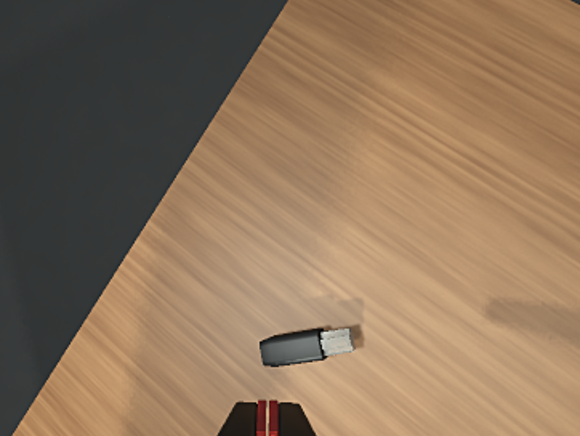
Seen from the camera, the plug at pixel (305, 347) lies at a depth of 26 cm.
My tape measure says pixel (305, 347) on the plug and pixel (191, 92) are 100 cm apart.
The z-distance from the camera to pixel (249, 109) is 27 cm.
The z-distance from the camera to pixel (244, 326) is 26 cm.
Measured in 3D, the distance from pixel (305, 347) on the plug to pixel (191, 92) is 100 cm.
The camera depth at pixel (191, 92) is 115 cm.
